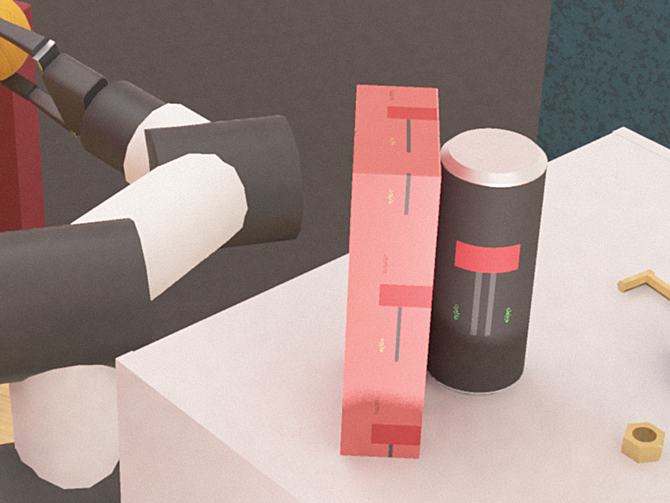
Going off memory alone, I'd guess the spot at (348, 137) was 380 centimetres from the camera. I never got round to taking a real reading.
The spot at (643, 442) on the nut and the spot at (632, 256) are 19 centimetres apart.
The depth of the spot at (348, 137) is 337.6 centimetres.
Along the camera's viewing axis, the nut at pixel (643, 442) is 88.2 centimetres out.
